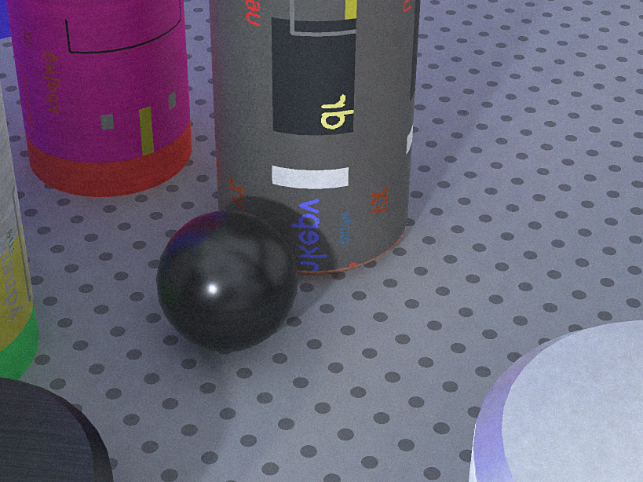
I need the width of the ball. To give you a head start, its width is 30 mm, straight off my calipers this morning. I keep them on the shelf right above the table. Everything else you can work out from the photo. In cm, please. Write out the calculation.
Physical size = 3.0 cm (as stated)
No estimate is needed, so the answer is 3.0 cm.
